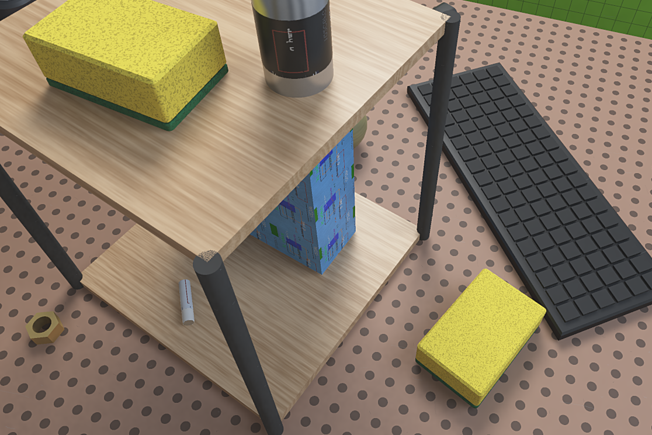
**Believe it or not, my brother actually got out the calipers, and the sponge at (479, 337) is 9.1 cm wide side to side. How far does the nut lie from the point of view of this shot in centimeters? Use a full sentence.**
The distance between the lens and the nut is 72.9 cm.

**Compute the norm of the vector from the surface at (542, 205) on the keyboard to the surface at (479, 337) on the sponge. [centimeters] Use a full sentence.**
The 3D distance between the surface at (542, 205) on the keyboard and the surface at (479, 337) on the sponge comes to 23.4 cm.

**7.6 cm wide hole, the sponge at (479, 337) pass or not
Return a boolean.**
False

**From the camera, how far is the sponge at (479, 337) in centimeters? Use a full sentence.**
The range from the camera to the sponge at (479, 337) is 68.3 cm.

